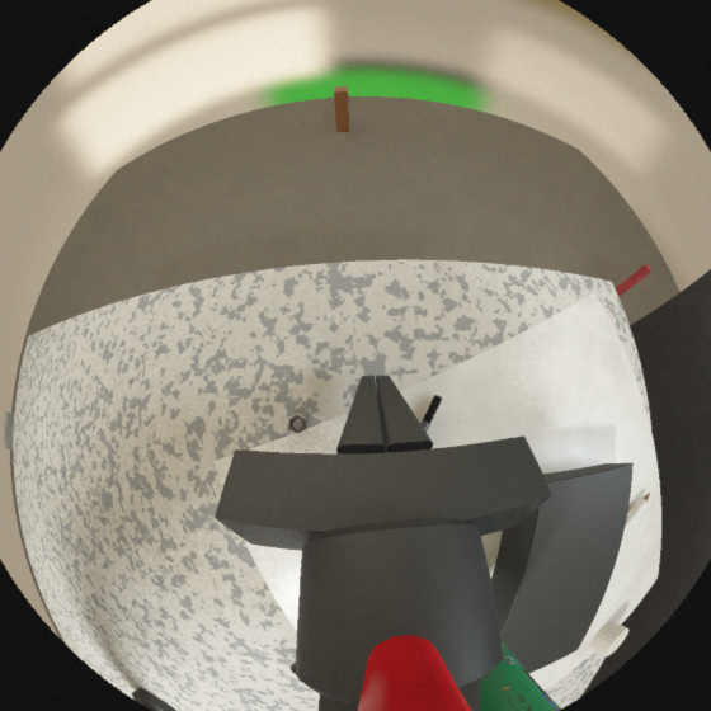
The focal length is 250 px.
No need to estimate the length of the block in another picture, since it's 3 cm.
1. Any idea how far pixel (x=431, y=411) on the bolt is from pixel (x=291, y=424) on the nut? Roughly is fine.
About 8 cm
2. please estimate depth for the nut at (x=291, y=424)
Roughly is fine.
About 15 cm
